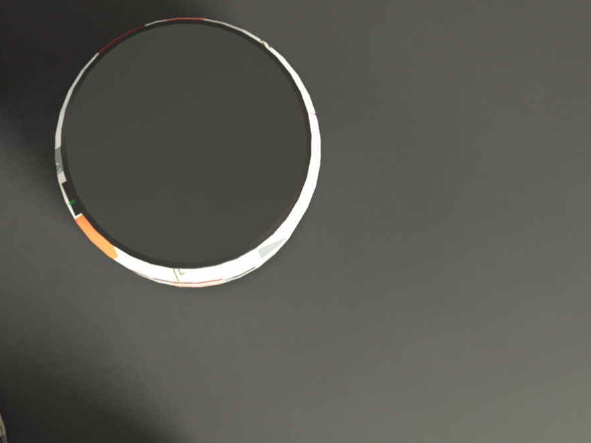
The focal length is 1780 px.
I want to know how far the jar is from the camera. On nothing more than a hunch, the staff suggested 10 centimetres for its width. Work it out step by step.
Actual span: about 8.7 cm
Edge pixels: (74, 82), (300, 217)
Apparent span = sqrt((300 - 74)^2 + (217 - 82)^2) = 263 px
Distance from the camera = focal length * actual span / apparent span = 1780 * 8.7 / 263 = 58.9 cm
